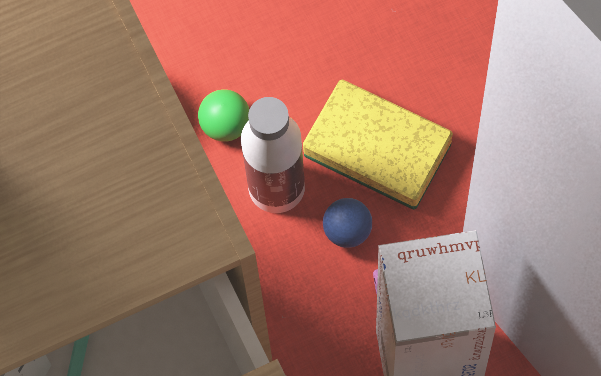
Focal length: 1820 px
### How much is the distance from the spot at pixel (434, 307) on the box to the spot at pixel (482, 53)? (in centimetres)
Approx. 35.9 cm.

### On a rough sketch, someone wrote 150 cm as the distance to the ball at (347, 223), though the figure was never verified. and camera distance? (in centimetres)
Approx. 143.5 cm.

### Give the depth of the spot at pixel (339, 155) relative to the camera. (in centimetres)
Approx. 147.1 cm.

